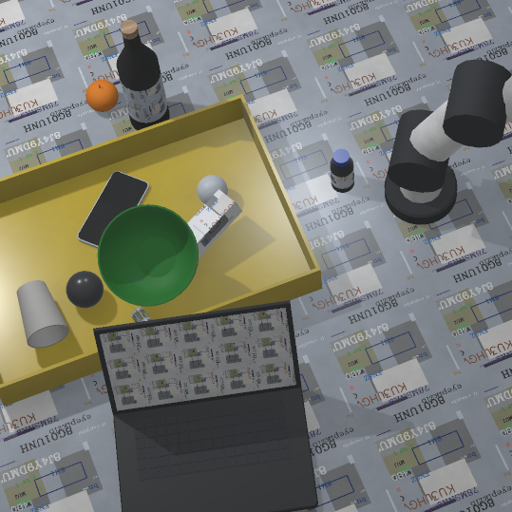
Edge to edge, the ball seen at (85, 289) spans 7 cm.
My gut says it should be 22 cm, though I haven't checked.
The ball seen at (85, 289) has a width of 7 cm.
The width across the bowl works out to 18 cm.
